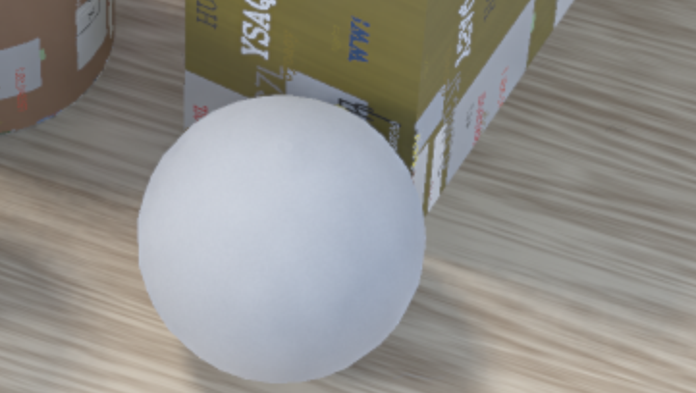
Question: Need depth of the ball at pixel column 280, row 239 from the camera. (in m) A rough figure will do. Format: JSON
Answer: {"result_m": 0.71}

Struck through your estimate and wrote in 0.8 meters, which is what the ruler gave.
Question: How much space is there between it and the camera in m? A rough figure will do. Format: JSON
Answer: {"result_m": 0.8}

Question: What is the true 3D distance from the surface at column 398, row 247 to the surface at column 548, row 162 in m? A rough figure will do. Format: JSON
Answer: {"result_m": 0.1}

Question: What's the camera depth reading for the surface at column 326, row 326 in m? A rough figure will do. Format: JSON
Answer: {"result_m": 0.81}

